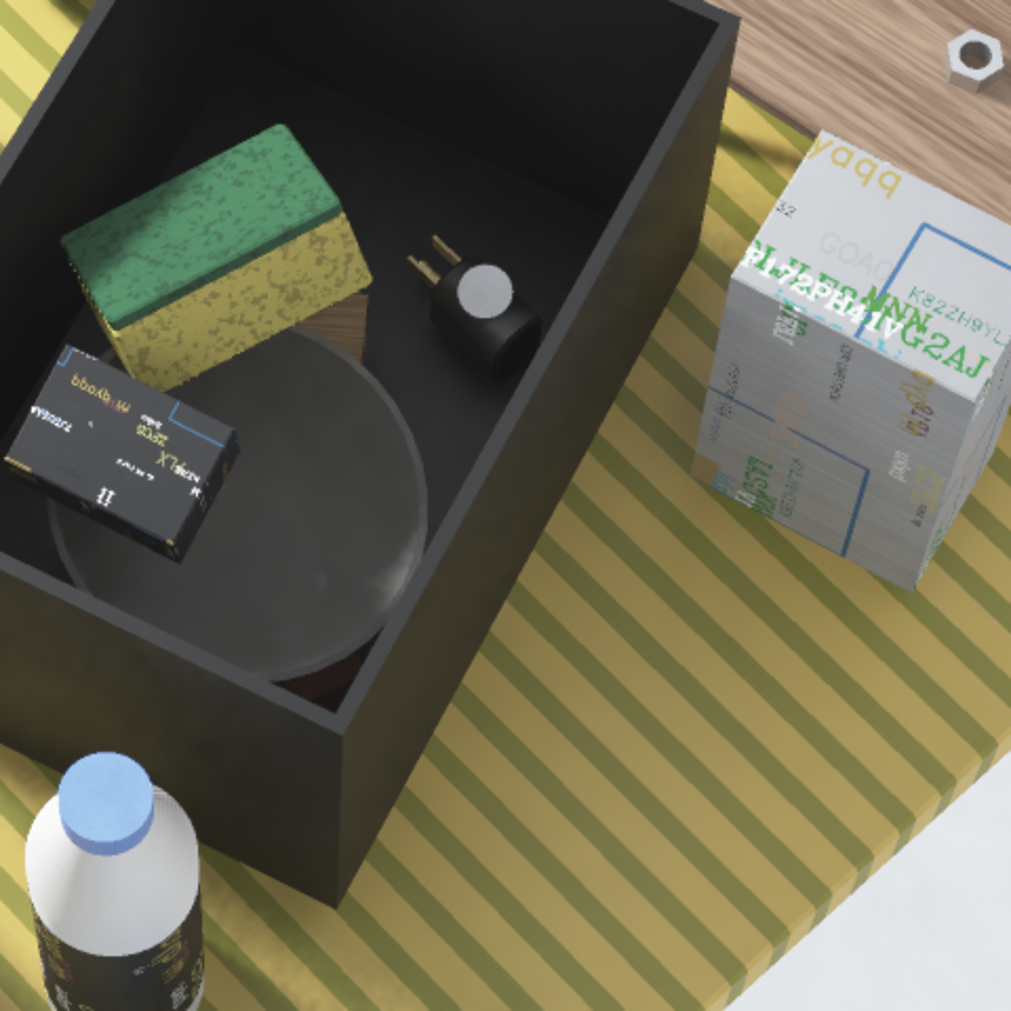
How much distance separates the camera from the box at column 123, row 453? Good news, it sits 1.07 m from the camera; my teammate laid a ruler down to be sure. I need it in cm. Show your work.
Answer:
Distance ~ 107.0 cm (from the question)
There's nothing to calculate: the depth is 107.0 cm.
